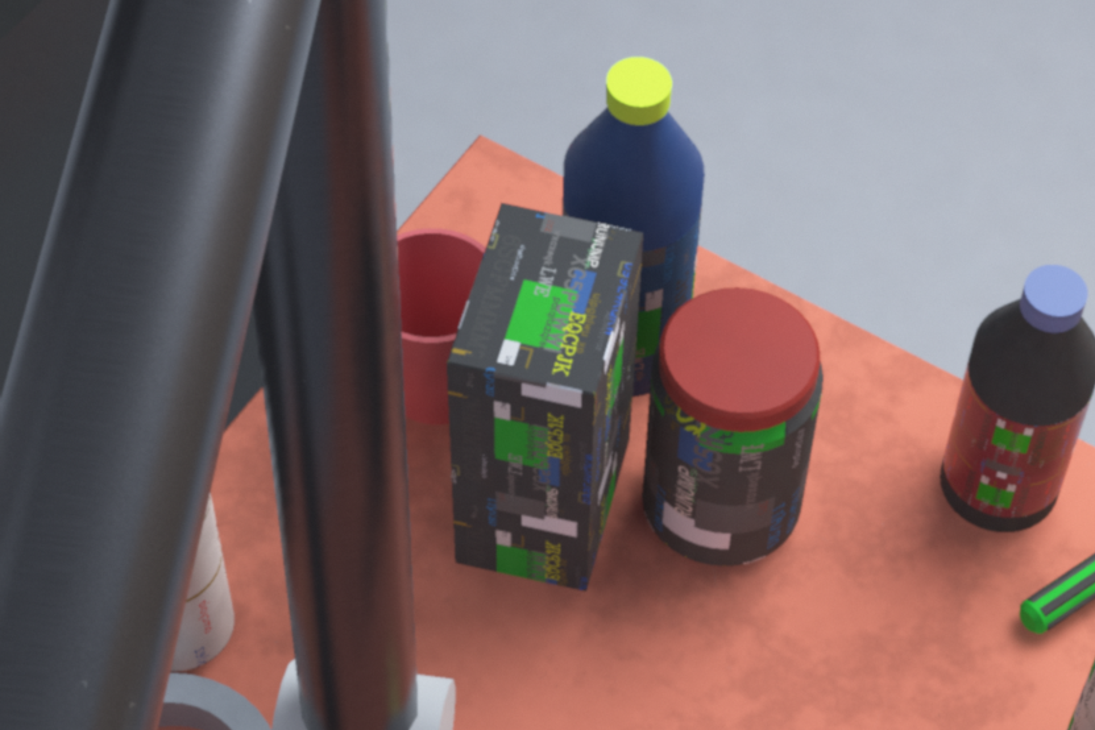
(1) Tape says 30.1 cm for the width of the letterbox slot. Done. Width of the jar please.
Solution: About 7.8 cm across.
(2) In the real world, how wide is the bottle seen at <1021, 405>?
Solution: The bottle seen at <1021, 405>: about 6.1 cm.
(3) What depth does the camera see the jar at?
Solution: 116.4 cm, roughly.
